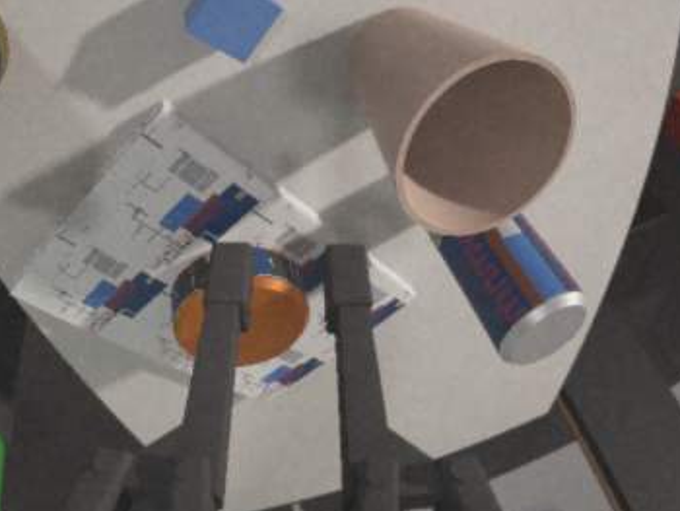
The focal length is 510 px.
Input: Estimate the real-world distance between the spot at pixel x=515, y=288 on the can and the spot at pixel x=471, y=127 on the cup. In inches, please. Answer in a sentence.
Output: The distance from the spot at pixel x=515, y=288 on the can to the spot at pixel x=471, y=127 on the cup is 3.3 inches.
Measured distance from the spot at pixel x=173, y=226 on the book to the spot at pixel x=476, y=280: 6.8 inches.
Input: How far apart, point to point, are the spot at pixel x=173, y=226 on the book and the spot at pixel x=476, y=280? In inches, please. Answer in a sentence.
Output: The segment joining the spot at pixel x=173, y=226 on the book and the spot at pixel x=476, y=280 has a length of 6.8 inches.
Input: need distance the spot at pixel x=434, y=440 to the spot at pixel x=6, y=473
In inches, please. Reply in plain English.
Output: Straight-line distance, the spot at pixel x=434, y=440 to the spot at pixel x=6, y=473: 96.9 inches.
